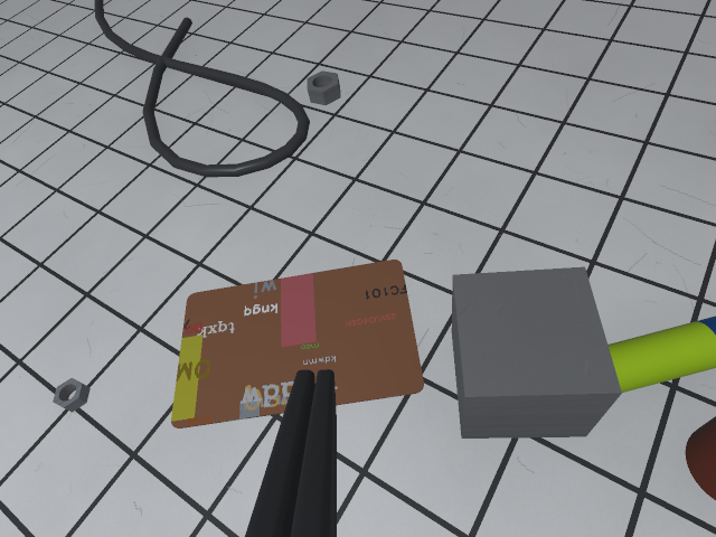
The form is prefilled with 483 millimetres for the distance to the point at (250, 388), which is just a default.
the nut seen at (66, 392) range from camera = 174 millimetres
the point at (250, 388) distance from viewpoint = 165 millimetres
